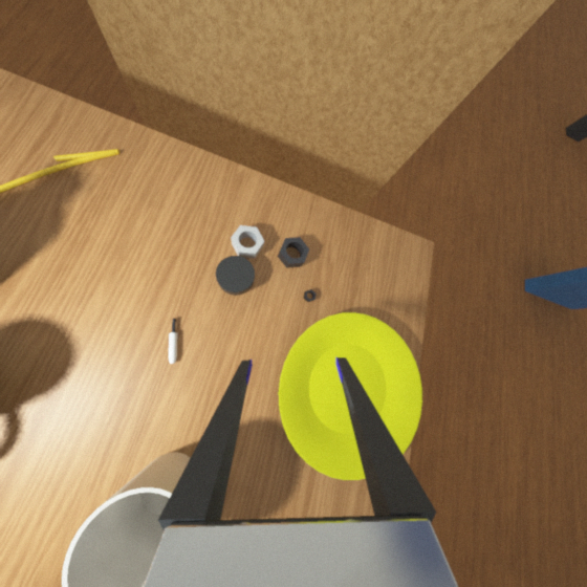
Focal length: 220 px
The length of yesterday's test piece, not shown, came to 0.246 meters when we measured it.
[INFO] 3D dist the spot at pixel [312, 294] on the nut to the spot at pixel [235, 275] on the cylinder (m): 0.112
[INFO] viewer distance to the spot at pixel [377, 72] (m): 0.453
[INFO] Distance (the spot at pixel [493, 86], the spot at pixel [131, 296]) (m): 2.693
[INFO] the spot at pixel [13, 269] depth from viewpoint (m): 0.249
